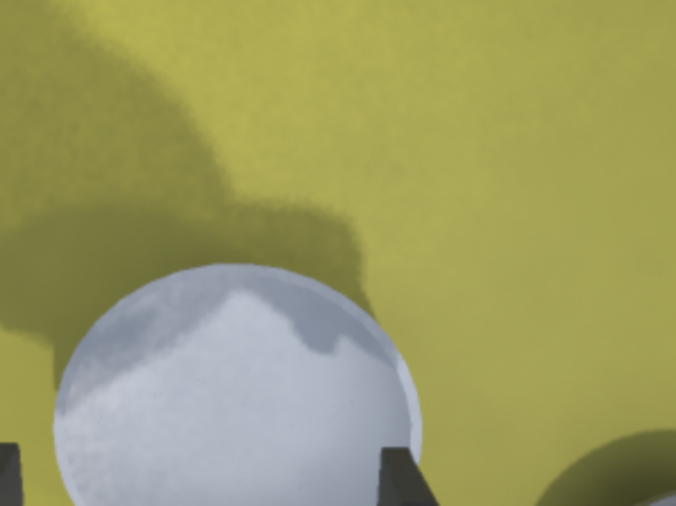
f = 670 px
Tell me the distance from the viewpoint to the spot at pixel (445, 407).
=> about 22.4 cm
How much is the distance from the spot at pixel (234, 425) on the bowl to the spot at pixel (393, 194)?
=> about 8.9 cm
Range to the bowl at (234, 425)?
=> about 21.4 cm
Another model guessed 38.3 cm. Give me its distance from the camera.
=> about 21.4 cm
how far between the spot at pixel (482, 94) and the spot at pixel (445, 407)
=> about 9.9 cm
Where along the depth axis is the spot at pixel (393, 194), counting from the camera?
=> about 20.3 cm
